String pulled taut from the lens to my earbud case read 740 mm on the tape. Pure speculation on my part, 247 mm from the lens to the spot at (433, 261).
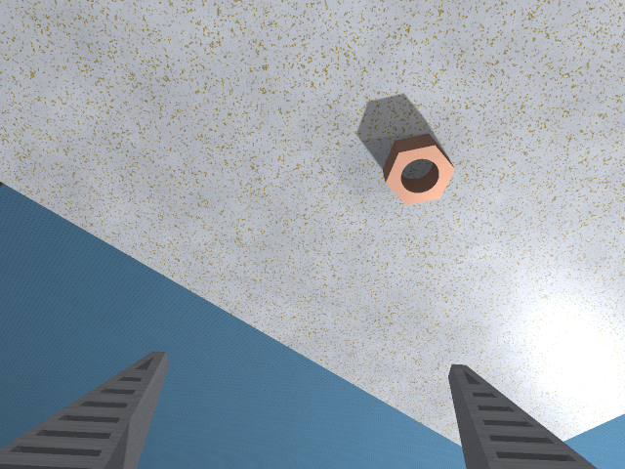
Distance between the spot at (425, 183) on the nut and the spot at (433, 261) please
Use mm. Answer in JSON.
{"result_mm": 77}
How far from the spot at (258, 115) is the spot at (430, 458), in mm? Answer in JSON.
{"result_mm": 1727}
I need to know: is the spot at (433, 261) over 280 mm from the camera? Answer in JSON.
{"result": true}
